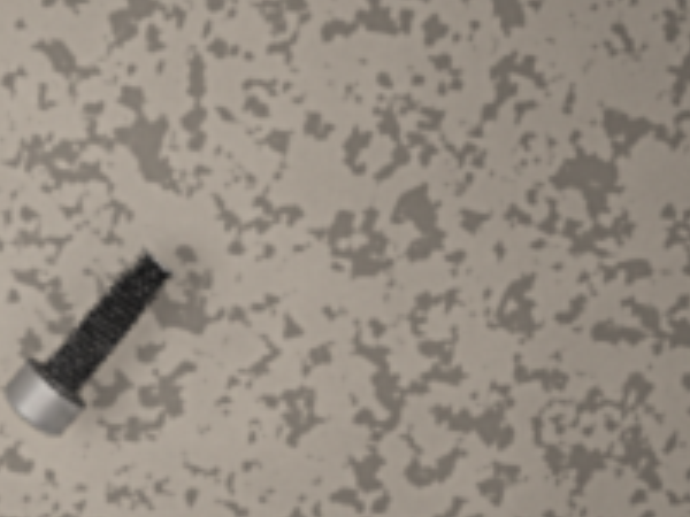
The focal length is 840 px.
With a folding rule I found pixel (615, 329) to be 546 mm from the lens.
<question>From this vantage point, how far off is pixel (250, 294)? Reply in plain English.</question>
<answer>It's 482 mm away.</answer>
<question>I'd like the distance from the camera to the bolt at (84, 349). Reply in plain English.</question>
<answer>428 mm from the camera.</answer>
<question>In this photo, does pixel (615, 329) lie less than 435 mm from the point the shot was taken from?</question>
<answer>No.</answer>
